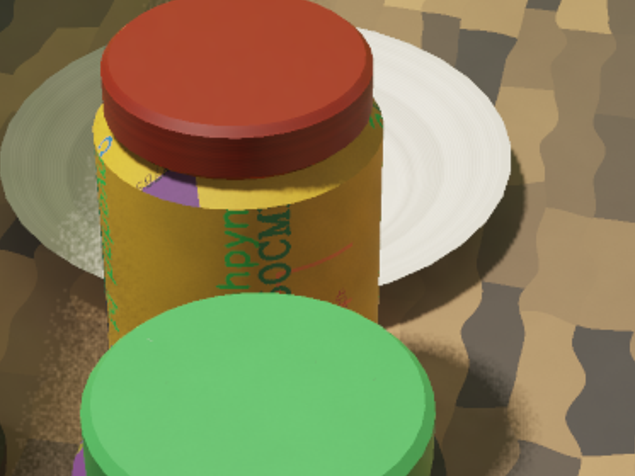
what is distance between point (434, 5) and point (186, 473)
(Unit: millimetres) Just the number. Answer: 419
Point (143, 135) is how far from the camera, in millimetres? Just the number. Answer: 471
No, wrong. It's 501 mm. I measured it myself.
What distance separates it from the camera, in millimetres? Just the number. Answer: 501
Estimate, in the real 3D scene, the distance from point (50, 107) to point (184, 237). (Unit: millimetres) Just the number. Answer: 224
